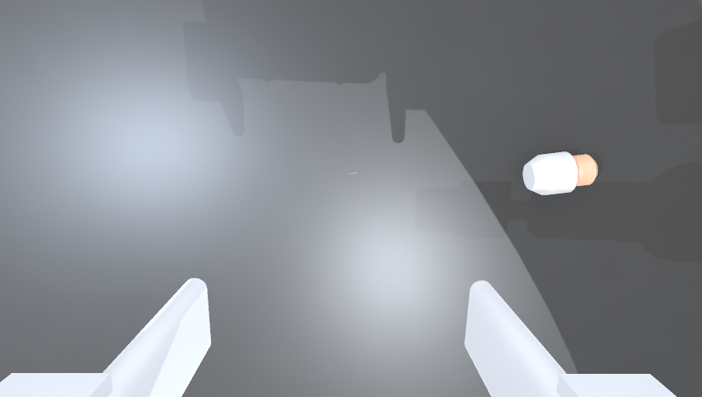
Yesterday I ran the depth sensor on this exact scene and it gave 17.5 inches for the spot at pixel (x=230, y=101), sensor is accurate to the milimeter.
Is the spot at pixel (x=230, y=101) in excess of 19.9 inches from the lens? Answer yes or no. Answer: No
